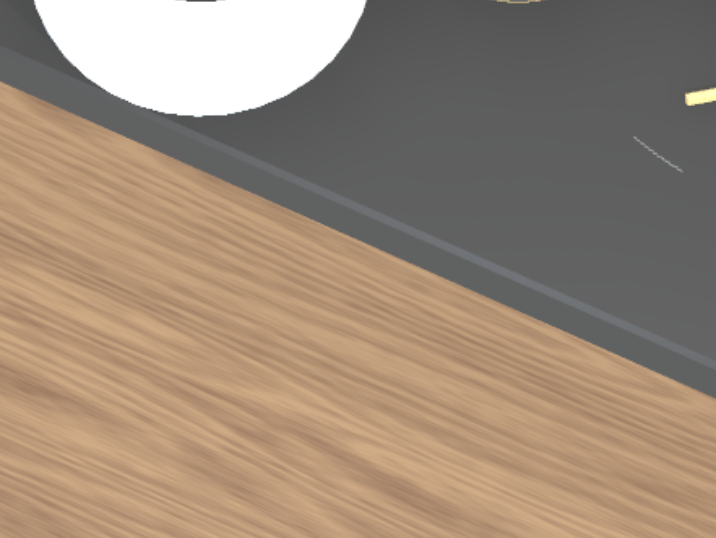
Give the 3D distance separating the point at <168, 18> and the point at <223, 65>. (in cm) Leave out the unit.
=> 2.3
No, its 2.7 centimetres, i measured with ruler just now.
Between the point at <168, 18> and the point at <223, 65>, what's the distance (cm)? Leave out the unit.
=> 2.7
